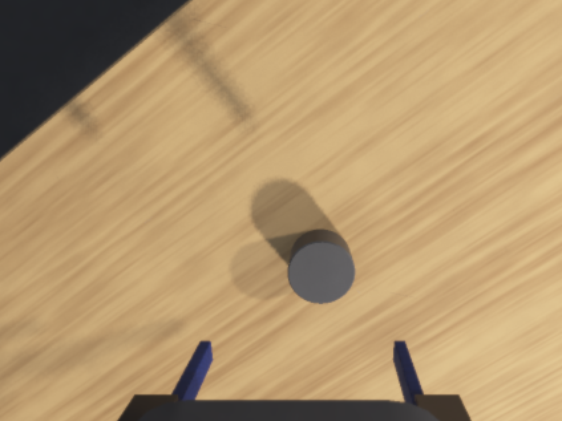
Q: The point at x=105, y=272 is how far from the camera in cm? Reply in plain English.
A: 24.6 cm.
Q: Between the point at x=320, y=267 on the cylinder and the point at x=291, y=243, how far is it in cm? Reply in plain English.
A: I get 3.2 cm.
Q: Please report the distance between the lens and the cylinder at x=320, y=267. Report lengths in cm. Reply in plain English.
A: The camera is 20.6 cm from the cylinder at x=320, y=267.
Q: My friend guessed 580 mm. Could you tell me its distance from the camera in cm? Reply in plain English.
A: Around 20.6 cm.
